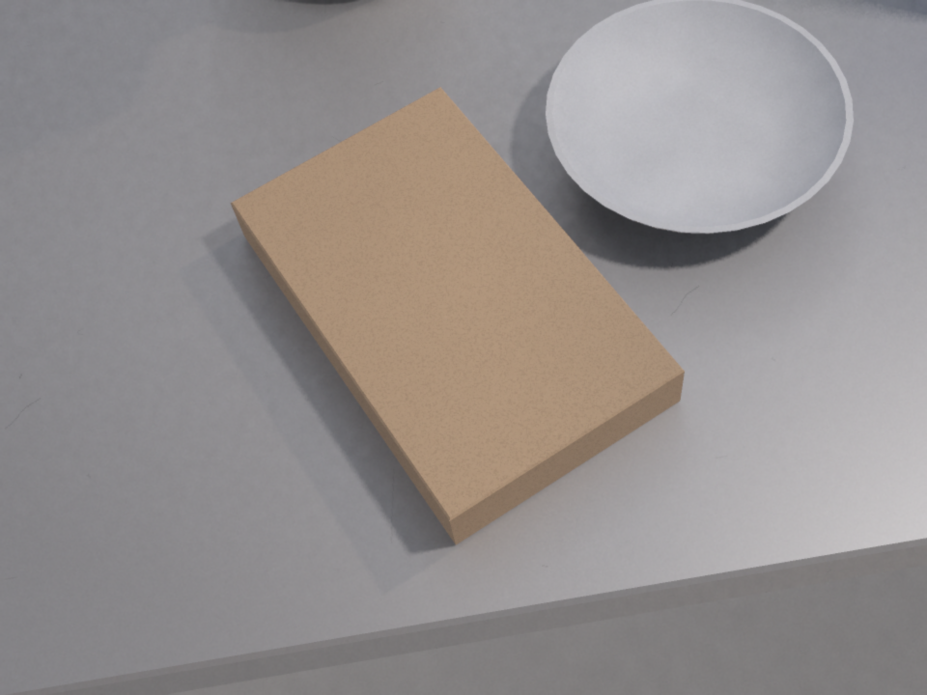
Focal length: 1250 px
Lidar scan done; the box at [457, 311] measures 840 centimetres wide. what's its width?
About 10.9 centimetres, going by the photo. Is 840 centimetres a typo?
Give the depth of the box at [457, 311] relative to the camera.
49.8 centimetres
